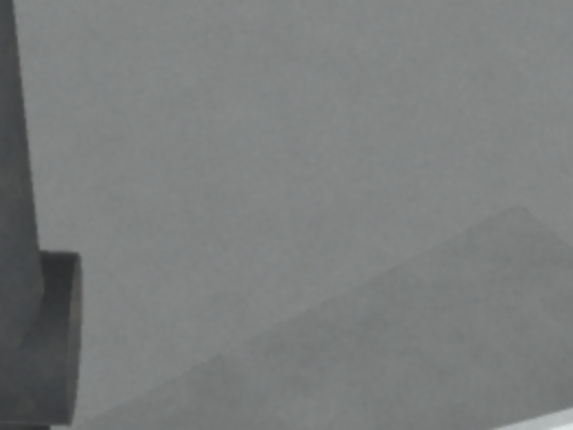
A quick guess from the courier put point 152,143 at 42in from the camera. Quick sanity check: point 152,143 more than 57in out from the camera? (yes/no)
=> Yes
